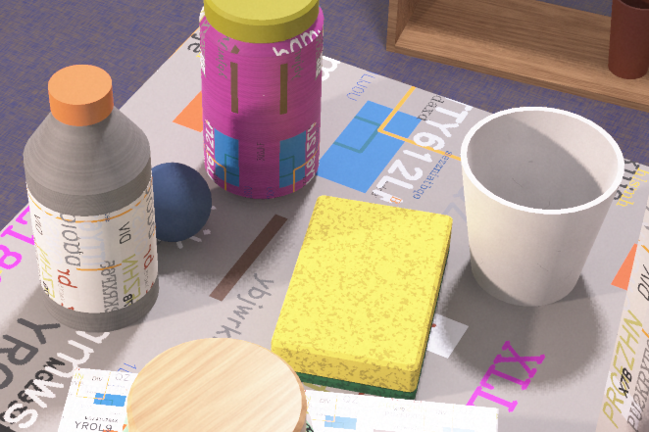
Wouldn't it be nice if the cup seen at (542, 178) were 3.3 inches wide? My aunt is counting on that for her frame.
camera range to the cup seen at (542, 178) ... 34.4 inches
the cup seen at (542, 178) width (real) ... 2.9 inches
